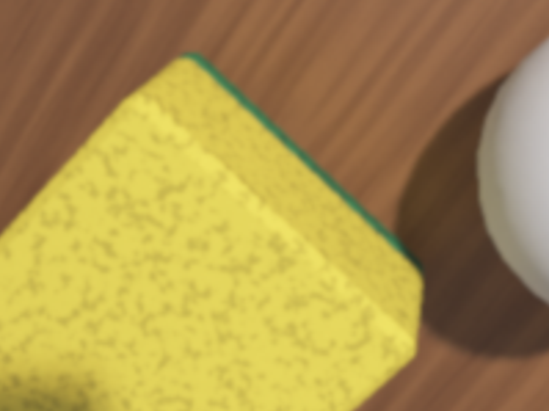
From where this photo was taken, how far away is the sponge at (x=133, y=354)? 204 millimetres from the camera.
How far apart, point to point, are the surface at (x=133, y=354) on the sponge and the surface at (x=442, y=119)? ~77 millimetres
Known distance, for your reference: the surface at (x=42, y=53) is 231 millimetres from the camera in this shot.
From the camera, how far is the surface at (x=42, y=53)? 231 millimetres from the camera.
